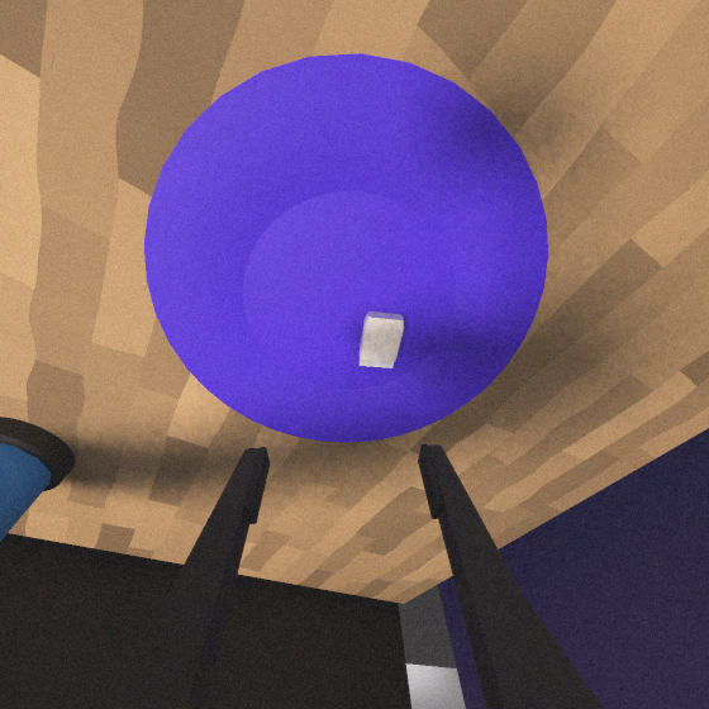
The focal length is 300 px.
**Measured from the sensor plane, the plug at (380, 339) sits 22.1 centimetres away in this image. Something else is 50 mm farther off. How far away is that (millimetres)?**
271 mm

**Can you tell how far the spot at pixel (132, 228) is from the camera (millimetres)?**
186 mm

